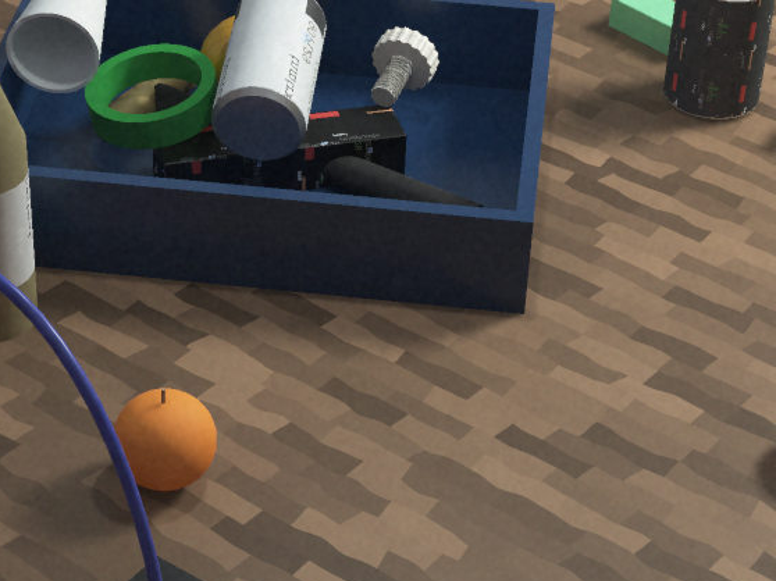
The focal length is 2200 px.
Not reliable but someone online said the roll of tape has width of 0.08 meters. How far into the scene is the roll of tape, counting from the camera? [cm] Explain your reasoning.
Actual size ≈ 9.3 cm
Opposite edges: (89, 112), (216, 81)
Size in the image = √((216 − 89)² + (112 − 81)²) = 131 px
Depth = focal length × actual size ÷ size in the image = 2200 × 9.3 ÷ 131 = 156.2 cm
